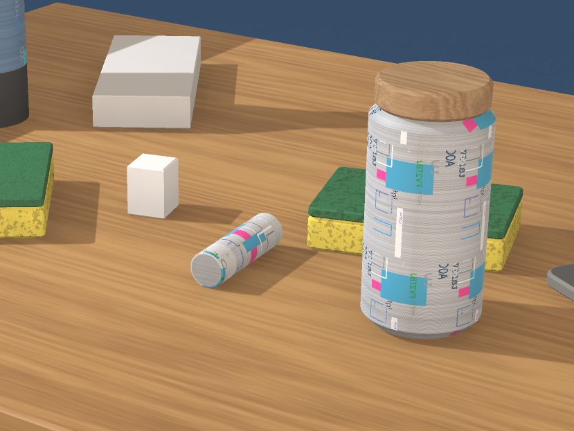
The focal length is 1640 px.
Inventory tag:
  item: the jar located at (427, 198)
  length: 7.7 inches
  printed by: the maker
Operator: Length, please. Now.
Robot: 7.7 inches
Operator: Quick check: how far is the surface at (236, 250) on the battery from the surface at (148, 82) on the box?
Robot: Approx. 16.3 inches
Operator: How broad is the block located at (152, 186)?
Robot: Approx. 1.7 inches
